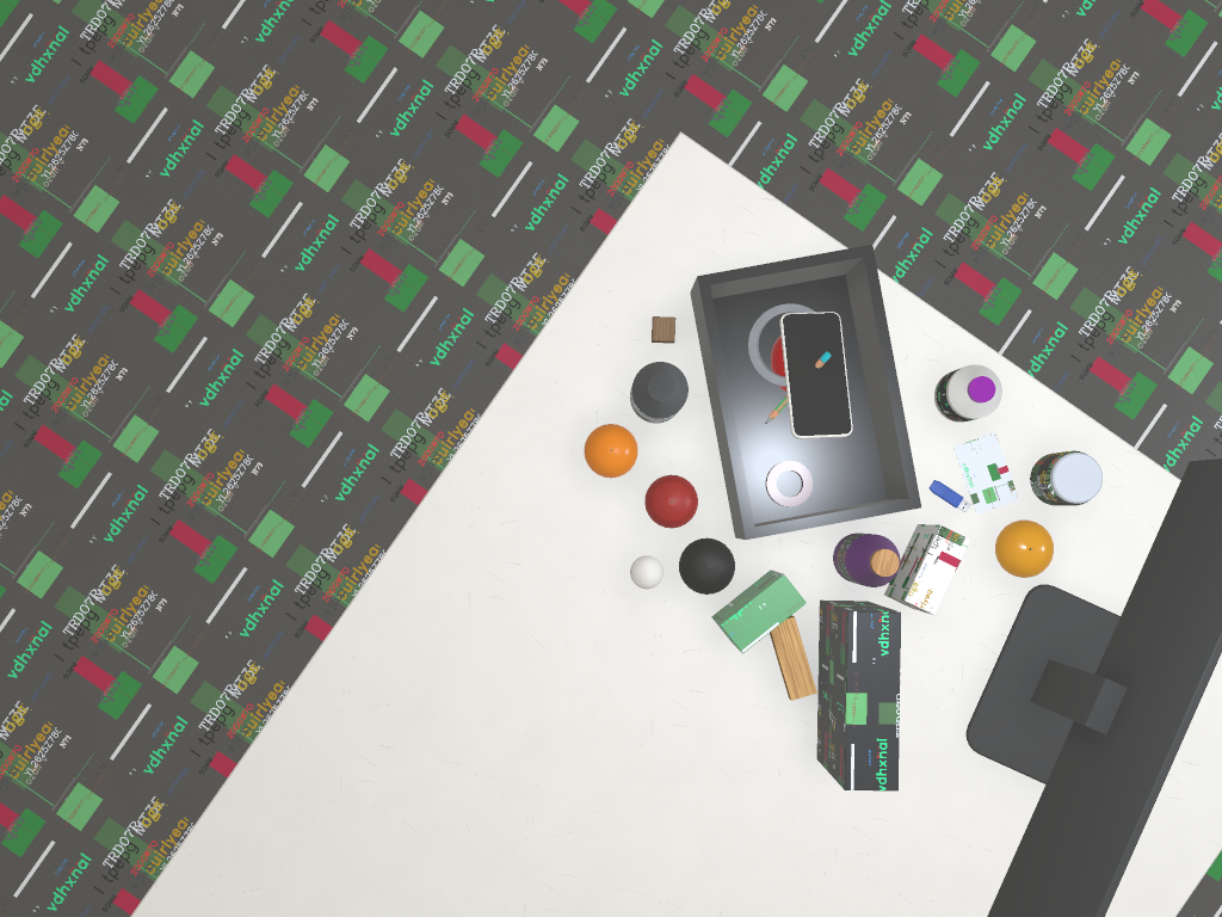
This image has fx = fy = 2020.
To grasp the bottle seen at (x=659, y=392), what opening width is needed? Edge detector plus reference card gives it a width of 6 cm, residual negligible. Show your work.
Actual size ≈ 6.0 cm (your figure)
There's nothing to calculate: the width is 6.0 cm.
